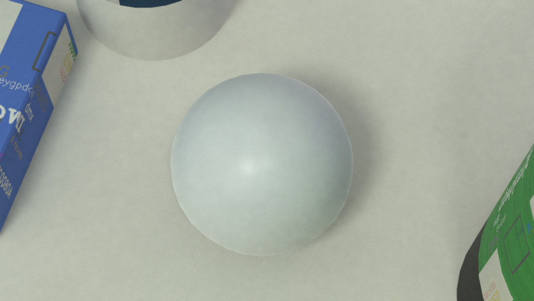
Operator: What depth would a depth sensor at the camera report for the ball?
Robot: 33.9 cm
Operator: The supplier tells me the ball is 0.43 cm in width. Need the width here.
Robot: It looks closer to 5.8 cm, so I'd double-check that 0.43 cm.
